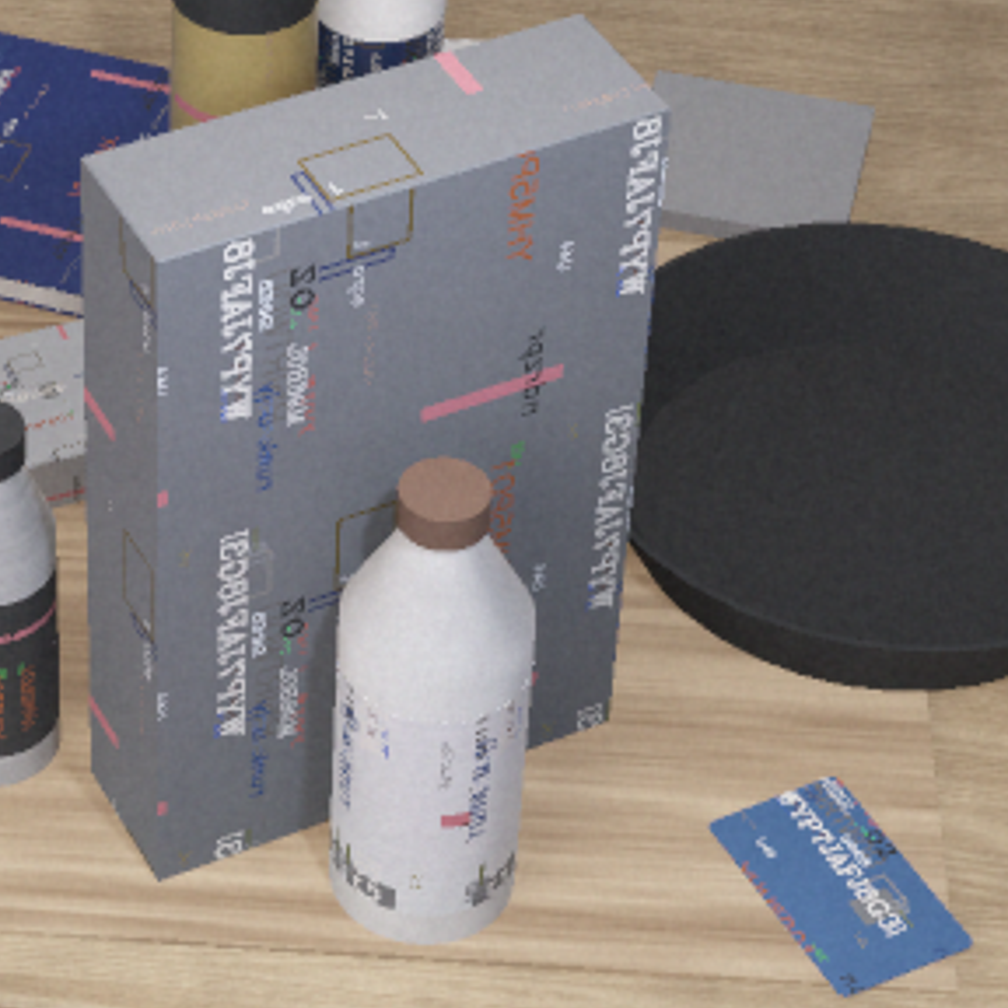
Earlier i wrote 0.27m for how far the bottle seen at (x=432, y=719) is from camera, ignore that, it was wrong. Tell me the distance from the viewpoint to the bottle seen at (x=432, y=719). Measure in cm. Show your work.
Actual span ≈ 6.2 cm
Endpoints: (339, 697), (527, 705)
Apparent span = √((527 - 339)² + (705 - 697)²) = 188 px
Focal length ≈ 3850 px
Distance from the camera = focal length · actual span / apparent span = 3850 · 6.2 / 188 = 127.0 cm
